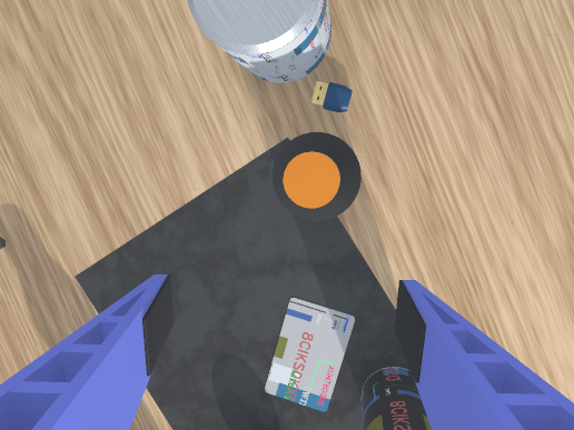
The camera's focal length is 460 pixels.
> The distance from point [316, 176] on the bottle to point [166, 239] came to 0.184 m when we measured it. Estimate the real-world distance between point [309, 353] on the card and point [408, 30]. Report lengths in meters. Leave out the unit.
0.26
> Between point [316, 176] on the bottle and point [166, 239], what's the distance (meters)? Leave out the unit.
0.184
